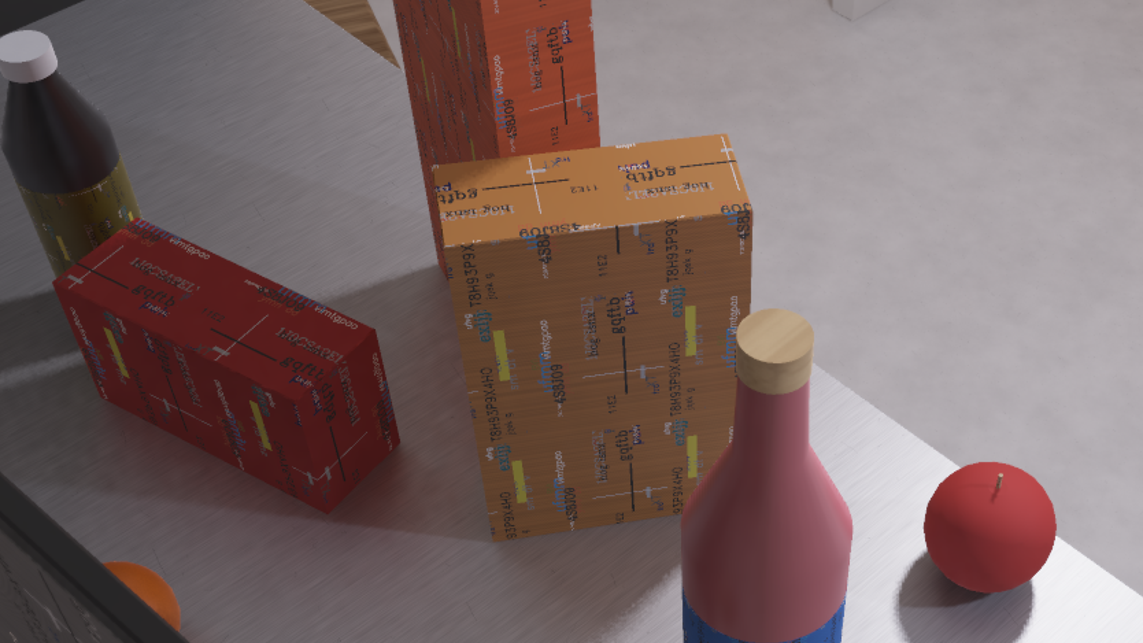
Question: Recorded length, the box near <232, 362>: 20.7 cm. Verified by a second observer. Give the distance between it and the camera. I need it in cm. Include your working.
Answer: Real size = 20.7 cm (given)
Edges: (63, 273), (396, 445)
Apparent size = √((396 - 63)² + (445 - 273)²) = 375 px
Focal length ≈ 1620 px
Depth = focal length × real size / apparent size = 1620 × 20.7 / 375 = 89.4 cm
